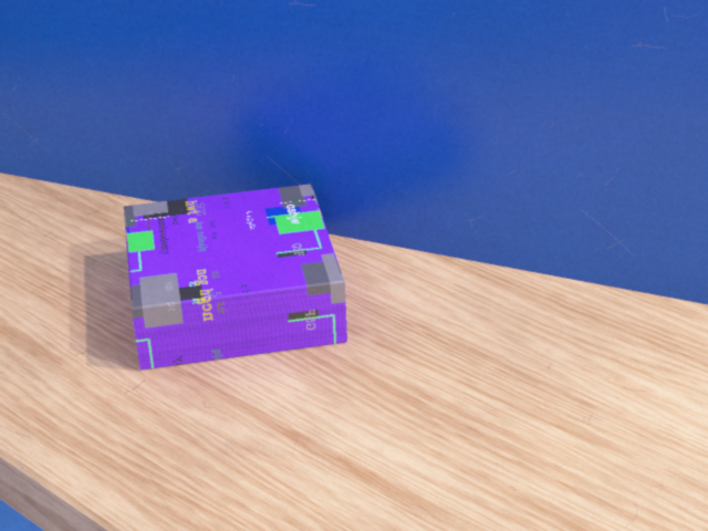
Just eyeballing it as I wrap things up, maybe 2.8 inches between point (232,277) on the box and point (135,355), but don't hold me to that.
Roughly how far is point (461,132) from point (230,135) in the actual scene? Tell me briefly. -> Approximately 4.7 inches.
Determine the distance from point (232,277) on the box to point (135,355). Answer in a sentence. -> I get 2.2 inches.
